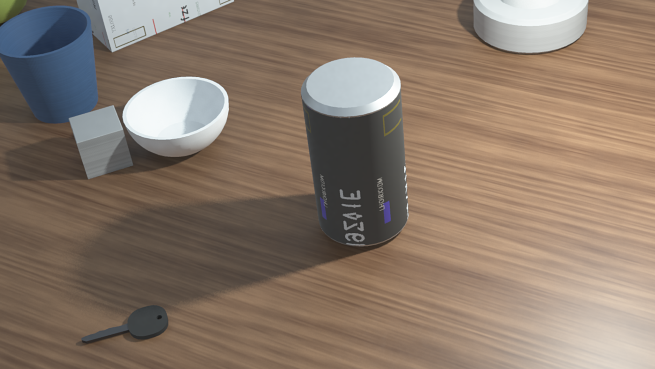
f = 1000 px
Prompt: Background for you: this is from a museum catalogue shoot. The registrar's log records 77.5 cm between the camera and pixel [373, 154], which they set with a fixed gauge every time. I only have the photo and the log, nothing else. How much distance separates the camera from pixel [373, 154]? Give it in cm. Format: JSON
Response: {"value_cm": 77.5}

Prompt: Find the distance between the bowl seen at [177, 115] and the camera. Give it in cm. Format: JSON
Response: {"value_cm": 99.8}

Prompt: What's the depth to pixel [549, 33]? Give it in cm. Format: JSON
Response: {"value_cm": 101.6}

